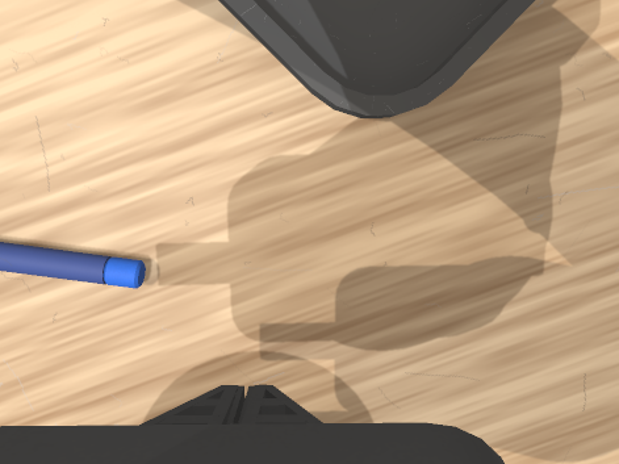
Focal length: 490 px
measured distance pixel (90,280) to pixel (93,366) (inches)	1.5
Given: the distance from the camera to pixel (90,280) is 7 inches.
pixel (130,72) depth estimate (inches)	6.9
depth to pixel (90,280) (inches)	7
